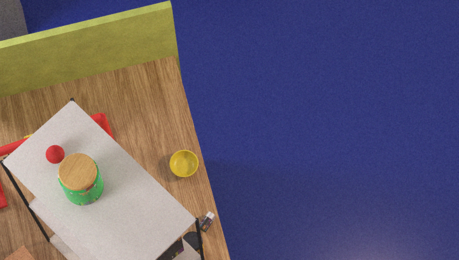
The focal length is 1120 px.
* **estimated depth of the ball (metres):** 2.34
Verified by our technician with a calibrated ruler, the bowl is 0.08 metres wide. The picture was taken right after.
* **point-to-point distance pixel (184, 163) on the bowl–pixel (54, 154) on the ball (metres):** 0.74
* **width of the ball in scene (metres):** 0.04
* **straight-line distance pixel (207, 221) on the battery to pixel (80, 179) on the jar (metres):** 0.76
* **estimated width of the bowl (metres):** 0.08
